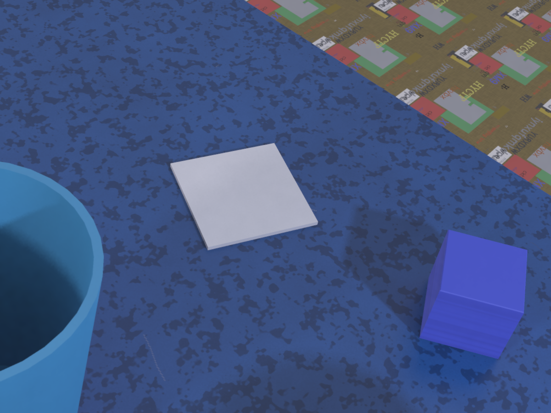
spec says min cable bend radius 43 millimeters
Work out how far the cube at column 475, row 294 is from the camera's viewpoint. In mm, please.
376 millimeters.

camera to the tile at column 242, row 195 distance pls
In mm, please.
442 millimeters.

